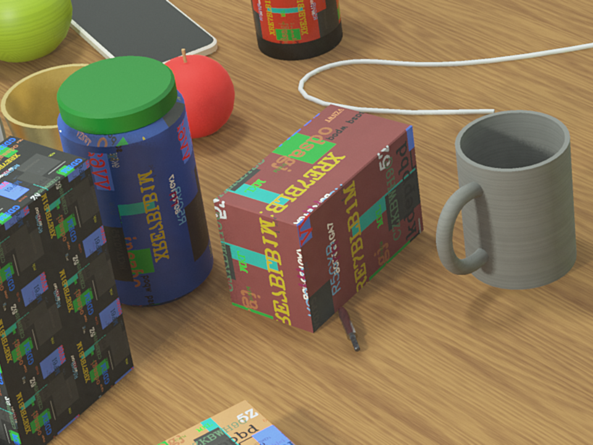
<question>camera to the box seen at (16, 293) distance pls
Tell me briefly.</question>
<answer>About 1.09 metres.</answer>
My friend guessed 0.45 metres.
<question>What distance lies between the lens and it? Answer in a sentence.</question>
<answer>Its depth is about 1.09 metres.</answer>
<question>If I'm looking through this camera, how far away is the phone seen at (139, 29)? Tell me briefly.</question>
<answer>Around 1.55 metres.</answer>
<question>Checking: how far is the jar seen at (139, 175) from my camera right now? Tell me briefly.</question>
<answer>Around 1.19 metres.</answer>
